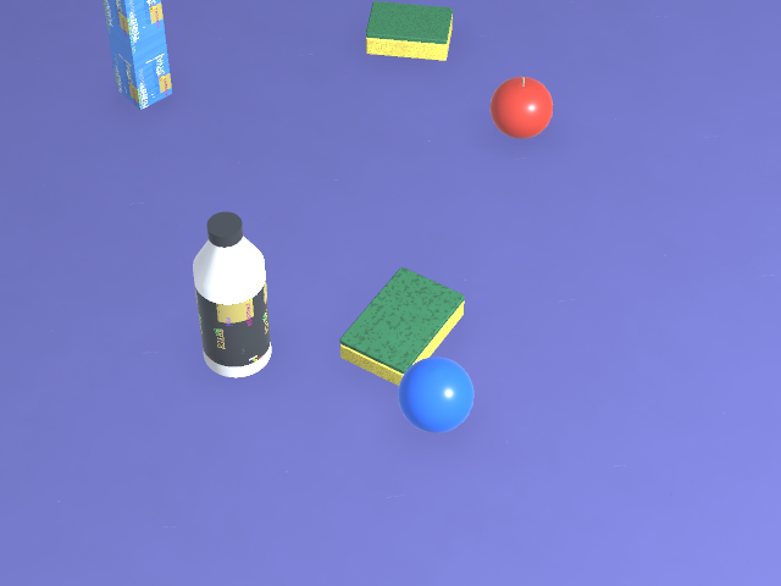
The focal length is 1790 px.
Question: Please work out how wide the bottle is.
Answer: roughly 0.2 feet

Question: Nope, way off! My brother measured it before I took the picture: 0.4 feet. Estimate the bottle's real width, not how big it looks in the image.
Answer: 0.4 feet, going by the figure you gave.

